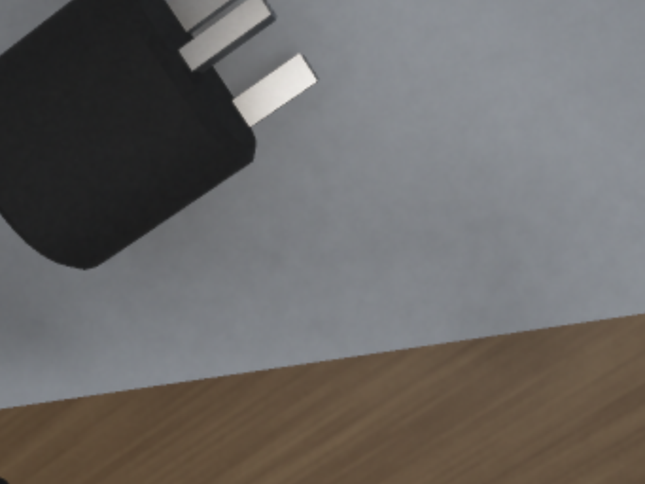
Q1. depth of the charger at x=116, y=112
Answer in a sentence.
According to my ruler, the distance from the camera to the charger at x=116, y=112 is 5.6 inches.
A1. No need to estimate: it's 5.6 inches.

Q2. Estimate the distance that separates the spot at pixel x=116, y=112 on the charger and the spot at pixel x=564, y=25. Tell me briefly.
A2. 4.7 inches

